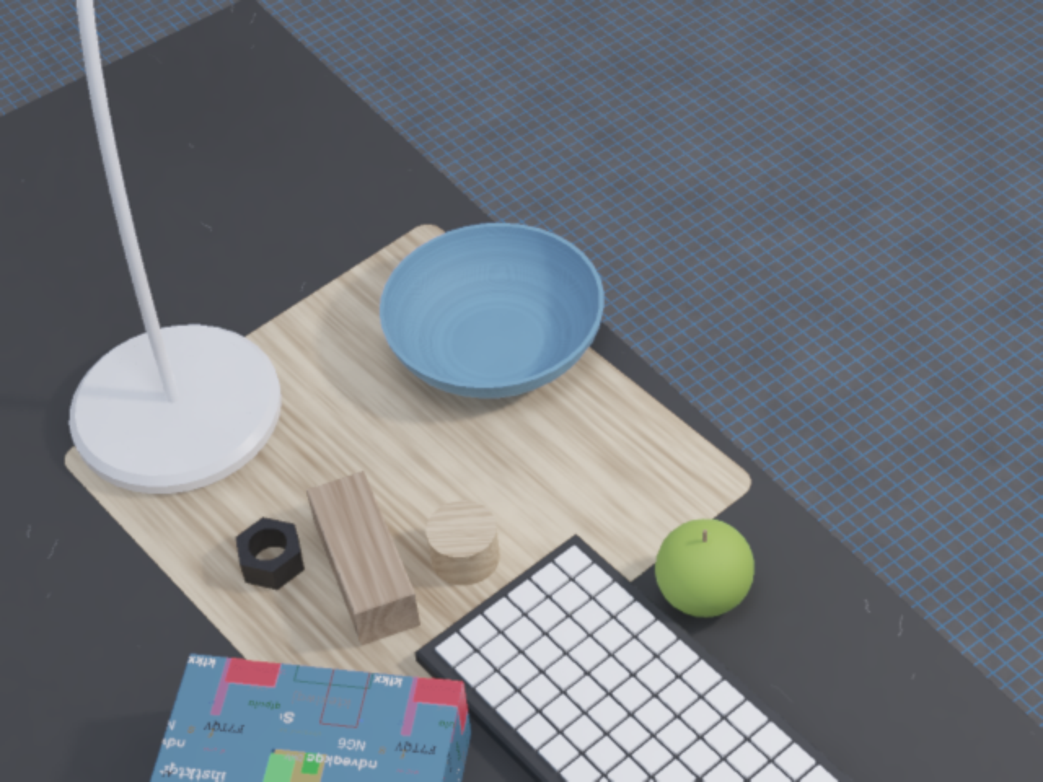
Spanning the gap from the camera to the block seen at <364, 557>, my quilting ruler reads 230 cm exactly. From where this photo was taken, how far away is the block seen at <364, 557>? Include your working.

Distance from the camera = 230.0 cm, as given
No estimate is needed, so the answer is 230.0 cm.
